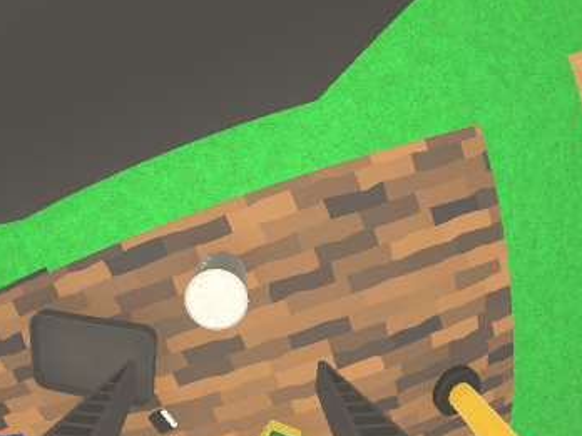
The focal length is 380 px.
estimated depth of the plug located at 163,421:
0.484 metres
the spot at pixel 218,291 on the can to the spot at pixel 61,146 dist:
0.532 metres
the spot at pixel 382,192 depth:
0.511 metres
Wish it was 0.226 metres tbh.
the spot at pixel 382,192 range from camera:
0.511 metres
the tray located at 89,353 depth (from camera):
0.467 metres
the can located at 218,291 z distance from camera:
0.368 metres
